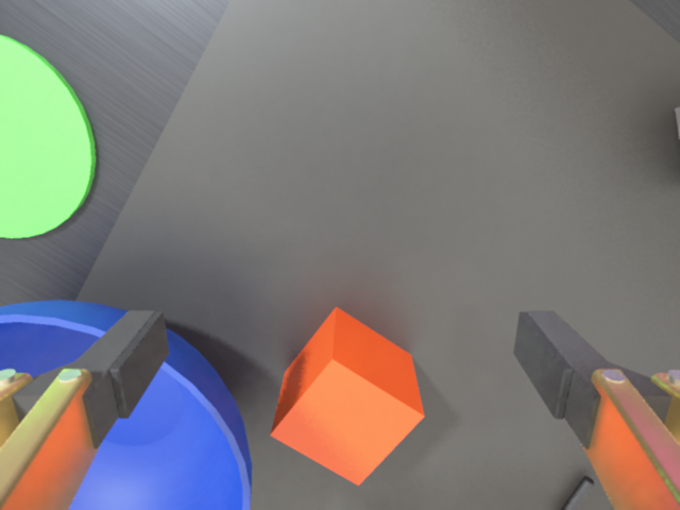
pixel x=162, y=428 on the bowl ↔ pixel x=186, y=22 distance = 20.3 centimetres.
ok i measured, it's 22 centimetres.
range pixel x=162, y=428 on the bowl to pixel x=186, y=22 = 22 centimetres.
